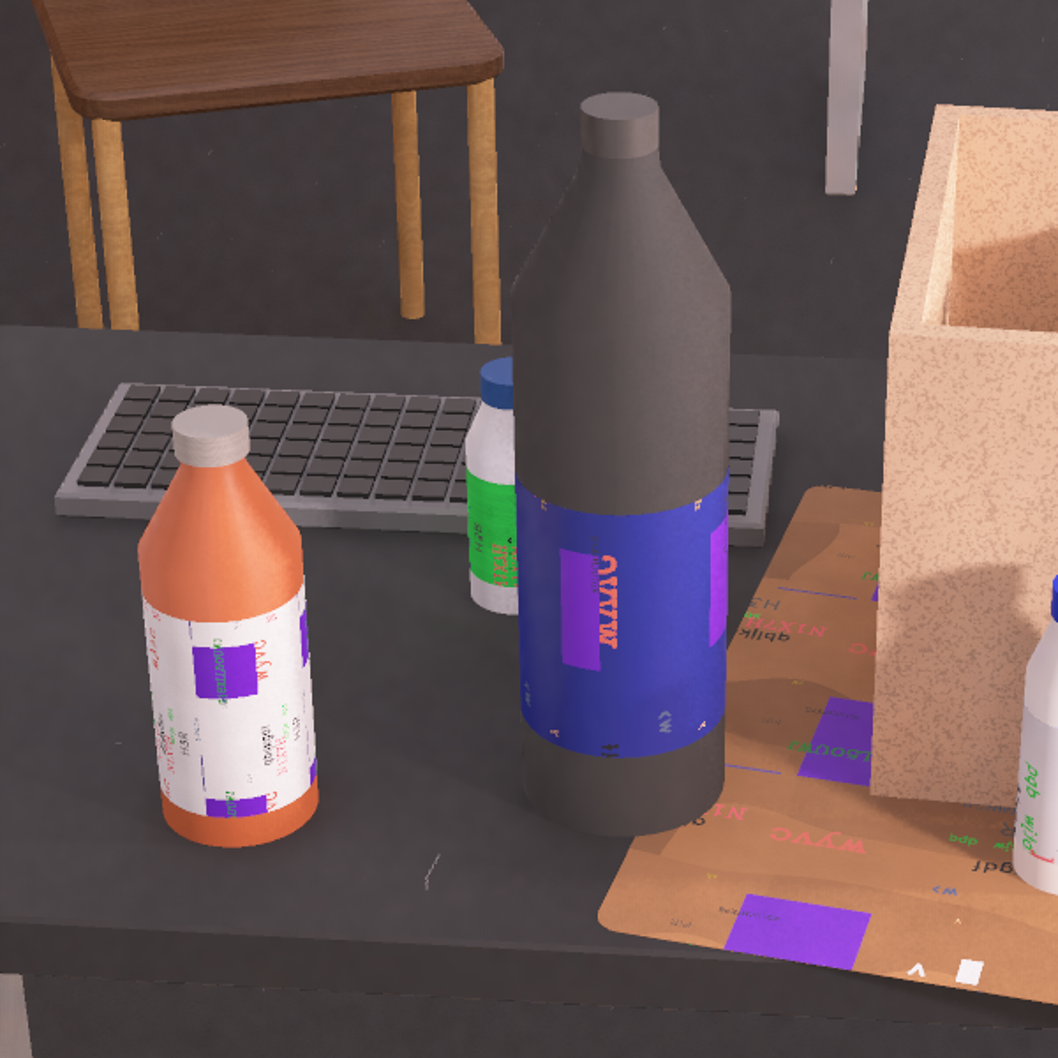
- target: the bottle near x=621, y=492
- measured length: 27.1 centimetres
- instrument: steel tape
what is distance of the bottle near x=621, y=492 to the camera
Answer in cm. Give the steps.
Physical size = 27.1 cm (your figure)
Edge pixels: (620, 92), (620, 836)
Apparent size = 836 − 92 = 744 px
Focal length ≈ 2960 px
Distance = focal length × physical size / apparent size = 2960 × 27.1 / 744 = 107.8 cm
